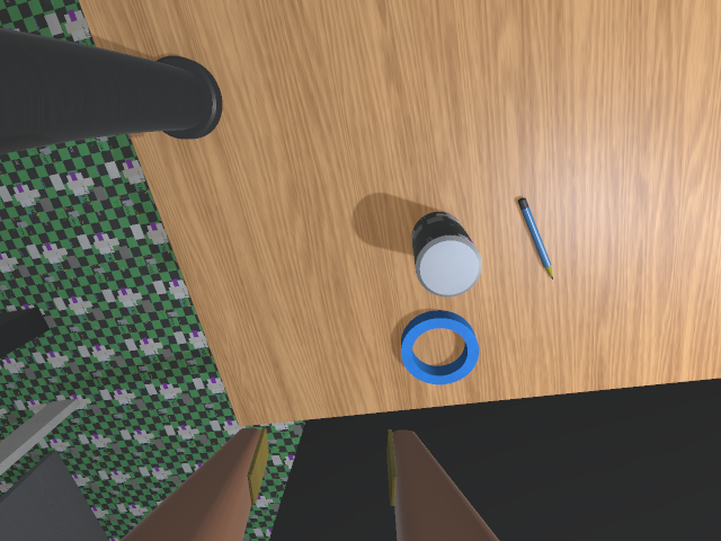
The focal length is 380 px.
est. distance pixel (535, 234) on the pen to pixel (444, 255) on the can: 17 cm
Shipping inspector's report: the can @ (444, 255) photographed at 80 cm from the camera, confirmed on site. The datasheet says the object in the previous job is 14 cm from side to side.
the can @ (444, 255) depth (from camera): 80 cm
